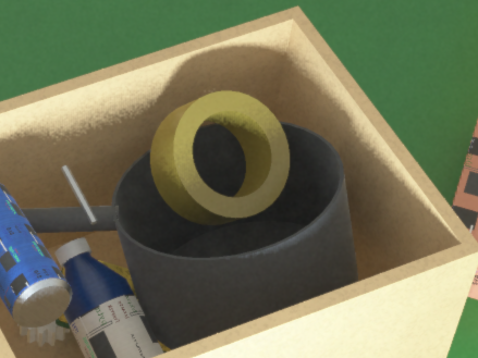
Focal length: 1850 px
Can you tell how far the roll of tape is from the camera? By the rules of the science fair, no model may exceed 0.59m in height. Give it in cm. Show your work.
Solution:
Actual size ≈ 12.1 cm
Endpoints: (154, 180), (285, 136)
Size in the image = √((285 − 154)² + (180 − 136)²) = 138 px
Distance from the camera = focal length × actual size / size in the image = 1850 × 12.1 / 138 = 162.2 cm
